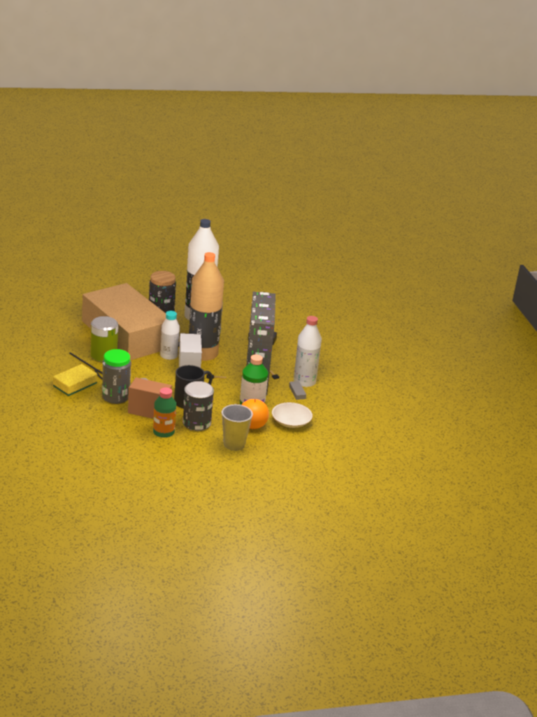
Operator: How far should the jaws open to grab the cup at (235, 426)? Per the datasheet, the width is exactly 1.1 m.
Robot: 1.1 m can't be right. It looks like about 0.07 m.
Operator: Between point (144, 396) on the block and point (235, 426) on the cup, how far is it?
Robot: 0.27 m
